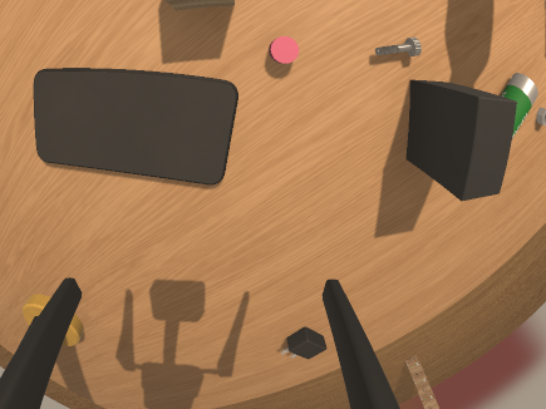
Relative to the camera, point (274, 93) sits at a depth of 0.181 m.
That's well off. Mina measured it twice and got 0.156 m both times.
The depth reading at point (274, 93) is 0.156 m.
